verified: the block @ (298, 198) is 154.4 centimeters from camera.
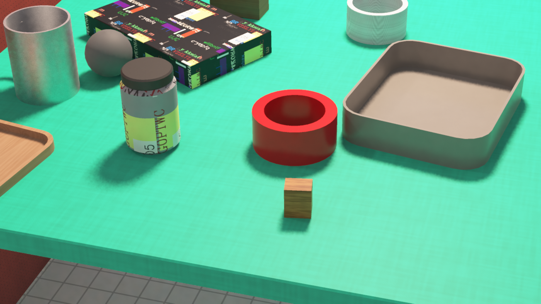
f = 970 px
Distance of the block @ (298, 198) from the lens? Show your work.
Depth = 154.4 cm (your figure)
There's nothing to calculate: the depth is 154.4 cm.
